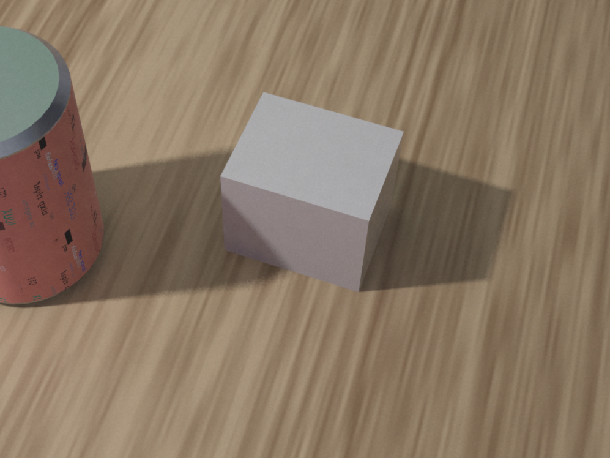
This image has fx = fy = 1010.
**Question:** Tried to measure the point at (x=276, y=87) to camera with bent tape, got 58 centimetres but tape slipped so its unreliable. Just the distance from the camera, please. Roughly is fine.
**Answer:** 55 centimetres

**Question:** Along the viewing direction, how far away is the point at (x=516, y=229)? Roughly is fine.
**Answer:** 50 centimetres

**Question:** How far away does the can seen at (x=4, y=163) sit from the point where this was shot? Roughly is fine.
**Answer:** 38 centimetres

